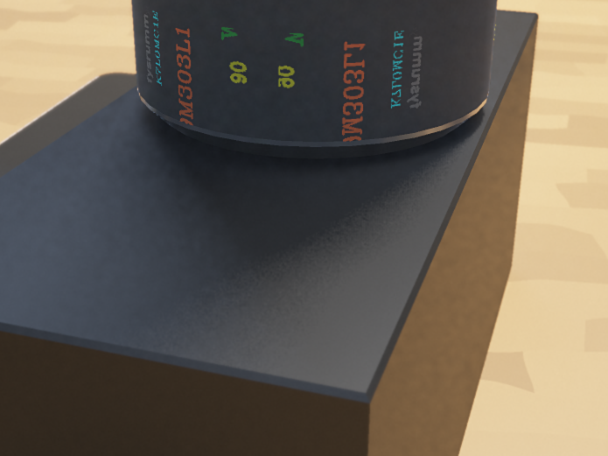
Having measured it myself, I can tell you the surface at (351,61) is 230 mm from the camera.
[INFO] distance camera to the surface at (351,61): 230 mm.
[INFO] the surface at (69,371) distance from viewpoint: 177 mm.
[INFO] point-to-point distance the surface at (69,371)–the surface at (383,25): 105 mm.
